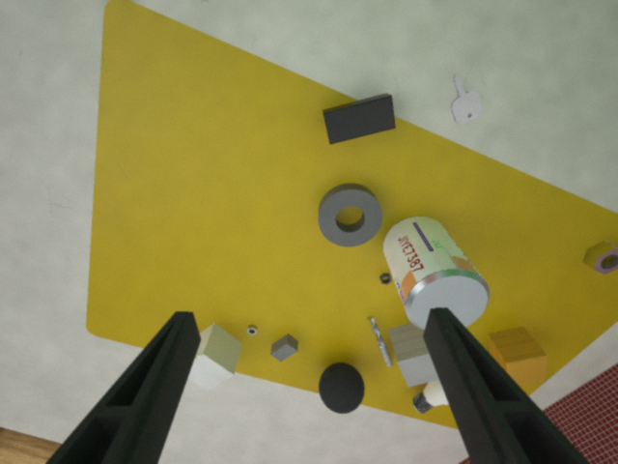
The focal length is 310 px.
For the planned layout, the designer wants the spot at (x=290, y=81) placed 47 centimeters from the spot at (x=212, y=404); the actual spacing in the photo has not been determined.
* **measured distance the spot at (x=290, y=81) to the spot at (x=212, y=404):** 51.9 centimeters
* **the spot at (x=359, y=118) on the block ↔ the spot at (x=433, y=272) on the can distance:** 15 centimeters
